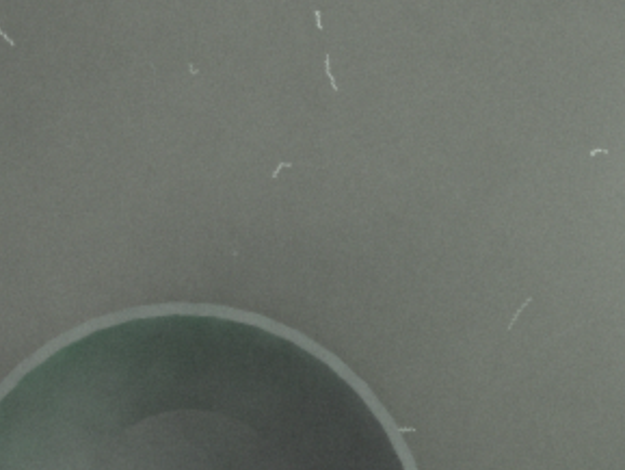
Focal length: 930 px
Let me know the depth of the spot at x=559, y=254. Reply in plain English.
Close to 27 centimeters.
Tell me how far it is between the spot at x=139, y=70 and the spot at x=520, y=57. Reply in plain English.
The distance is about 11 centimeters.
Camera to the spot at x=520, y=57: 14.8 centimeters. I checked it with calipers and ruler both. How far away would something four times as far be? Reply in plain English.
Going by the figure you gave, it's 59.2 centimeters.
